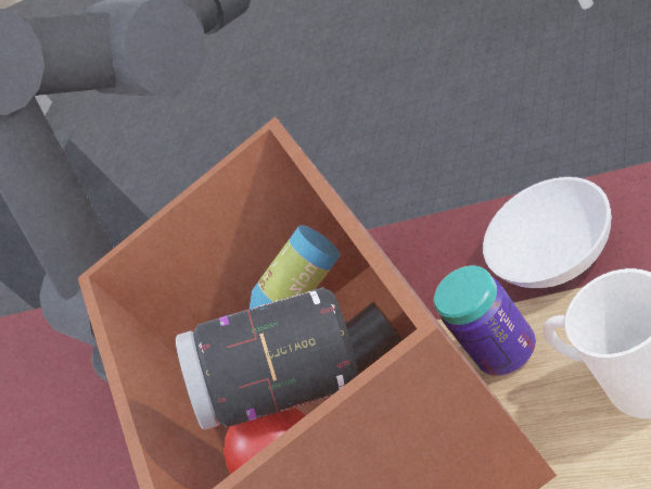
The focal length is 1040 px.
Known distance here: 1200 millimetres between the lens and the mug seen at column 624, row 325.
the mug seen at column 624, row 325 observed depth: 1200 millimetres
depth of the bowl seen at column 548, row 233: 1402 millimetres
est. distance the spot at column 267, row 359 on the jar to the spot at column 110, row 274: 423 millimetres
